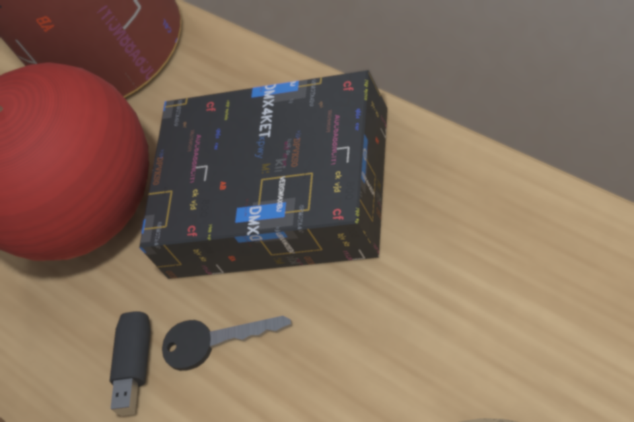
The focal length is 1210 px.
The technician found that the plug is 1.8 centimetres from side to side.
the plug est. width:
1.8 centimetres.
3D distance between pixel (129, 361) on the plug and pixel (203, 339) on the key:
3.9 centimetres.
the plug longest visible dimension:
5.5 centimetres.
